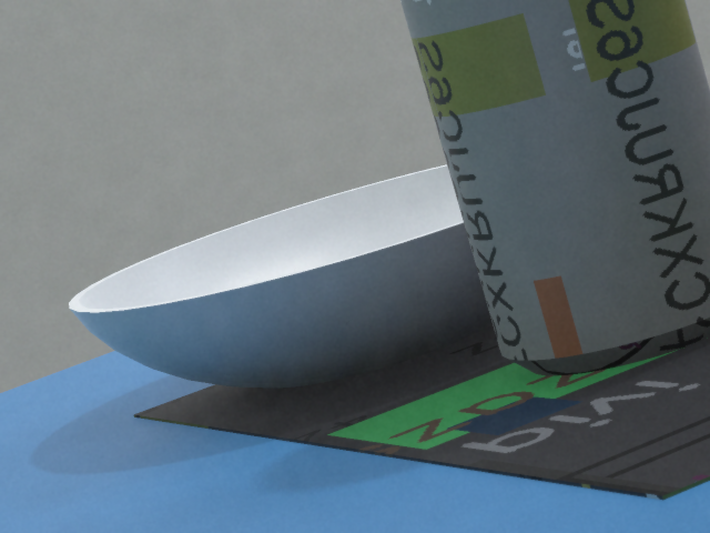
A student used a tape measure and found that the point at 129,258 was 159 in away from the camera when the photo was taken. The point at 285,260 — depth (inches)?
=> 36
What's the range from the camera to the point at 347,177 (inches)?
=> 158
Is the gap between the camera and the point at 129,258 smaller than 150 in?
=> no
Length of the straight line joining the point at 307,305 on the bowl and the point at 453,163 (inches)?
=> 3
